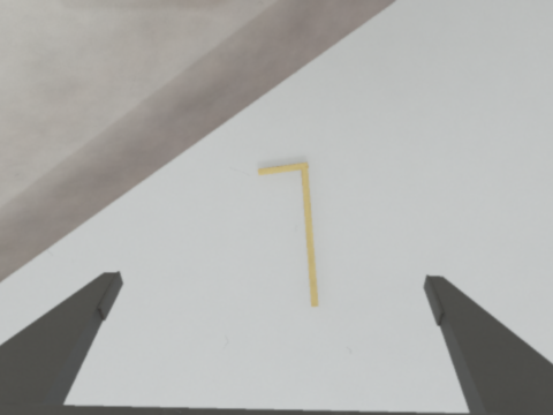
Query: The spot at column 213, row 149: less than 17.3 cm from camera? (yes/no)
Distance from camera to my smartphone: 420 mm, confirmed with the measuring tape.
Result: no
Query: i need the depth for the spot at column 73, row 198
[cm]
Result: 44.9
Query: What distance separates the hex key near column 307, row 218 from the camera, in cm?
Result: 24.6
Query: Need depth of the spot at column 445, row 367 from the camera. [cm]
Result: 21.7
